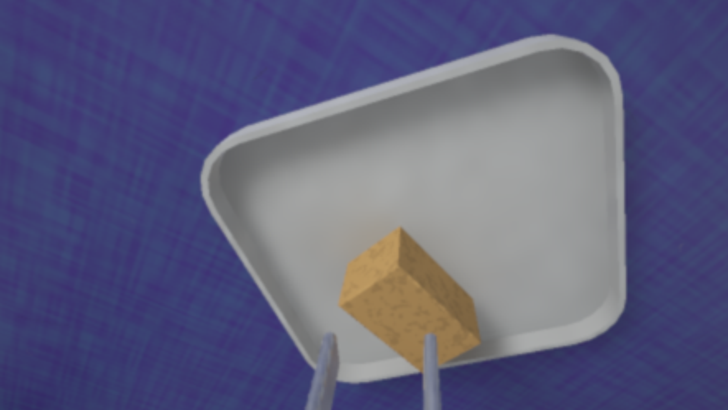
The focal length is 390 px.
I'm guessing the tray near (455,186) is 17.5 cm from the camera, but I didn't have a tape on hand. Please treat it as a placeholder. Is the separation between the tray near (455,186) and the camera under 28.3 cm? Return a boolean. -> True
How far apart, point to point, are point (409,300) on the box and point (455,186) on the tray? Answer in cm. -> Approx. 5.6 cm
